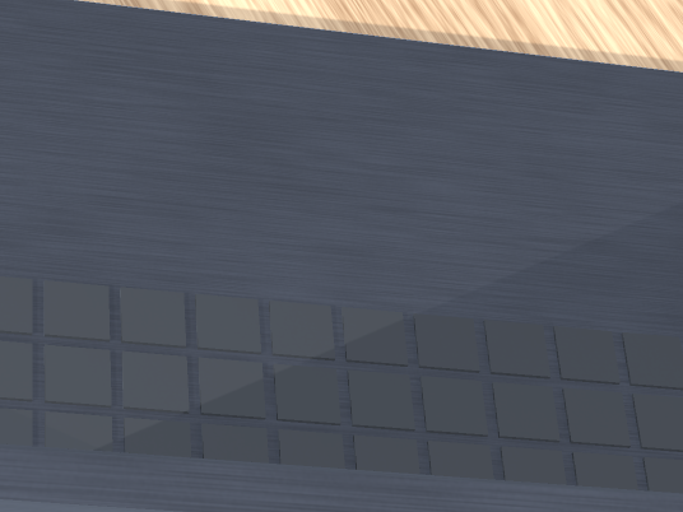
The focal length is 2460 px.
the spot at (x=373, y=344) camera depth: 0.62 m
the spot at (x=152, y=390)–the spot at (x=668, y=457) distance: 0.13 m
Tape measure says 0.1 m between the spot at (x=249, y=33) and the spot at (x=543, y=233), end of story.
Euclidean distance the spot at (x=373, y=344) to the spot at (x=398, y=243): 0.04 m
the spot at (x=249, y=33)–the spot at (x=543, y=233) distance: 0.1 m
